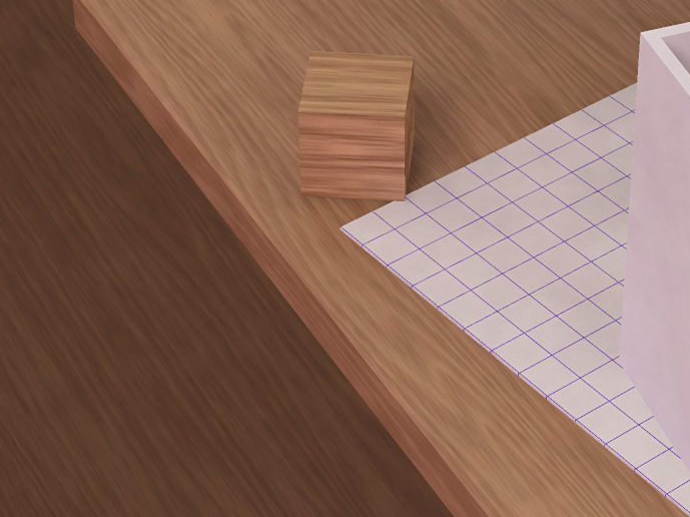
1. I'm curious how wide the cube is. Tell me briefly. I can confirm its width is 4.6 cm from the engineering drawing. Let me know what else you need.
4.6 cm wide.
